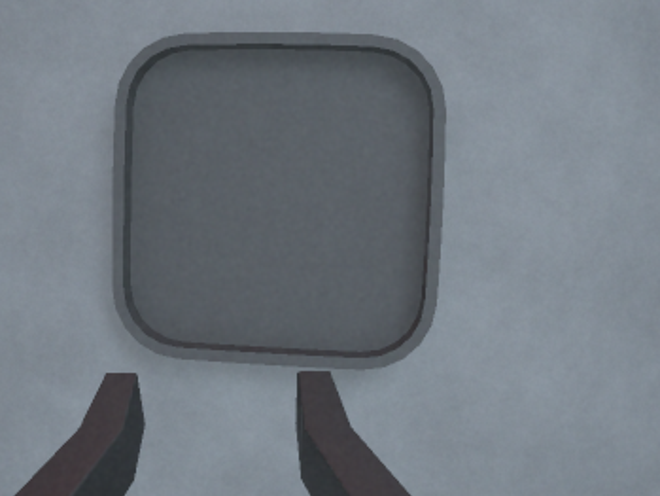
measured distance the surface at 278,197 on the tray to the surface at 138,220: 6.2 cm
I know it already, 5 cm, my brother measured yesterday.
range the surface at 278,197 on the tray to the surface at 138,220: 5 cm
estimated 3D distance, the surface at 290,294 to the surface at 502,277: 7.5 cm
